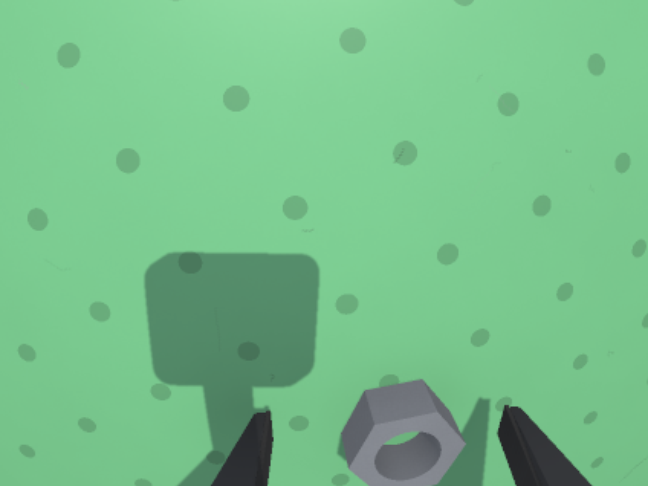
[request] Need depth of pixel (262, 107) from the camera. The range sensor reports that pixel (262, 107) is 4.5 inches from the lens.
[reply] Based on your figure, 4.5 inches.
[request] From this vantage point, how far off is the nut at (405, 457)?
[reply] Depth: 5.8 inches.
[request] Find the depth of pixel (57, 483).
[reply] 5.8 inches.
